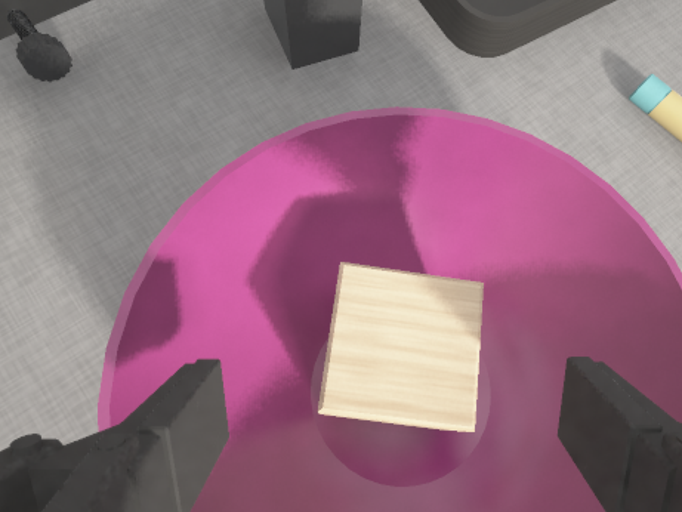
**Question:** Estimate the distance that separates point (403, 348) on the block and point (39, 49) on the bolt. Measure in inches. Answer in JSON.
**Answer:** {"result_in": 7.9}

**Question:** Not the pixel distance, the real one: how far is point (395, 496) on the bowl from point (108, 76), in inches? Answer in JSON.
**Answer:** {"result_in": 8.9}

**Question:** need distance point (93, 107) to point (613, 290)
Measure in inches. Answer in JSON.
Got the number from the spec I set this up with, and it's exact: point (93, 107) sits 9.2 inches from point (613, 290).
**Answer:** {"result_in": 9.2}

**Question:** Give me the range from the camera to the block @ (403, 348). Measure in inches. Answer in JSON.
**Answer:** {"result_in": 5.4}

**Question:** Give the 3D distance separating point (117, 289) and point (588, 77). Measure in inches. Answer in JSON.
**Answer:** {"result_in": 9.8}

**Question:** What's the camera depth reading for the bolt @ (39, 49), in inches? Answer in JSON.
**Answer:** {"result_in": 8.4}

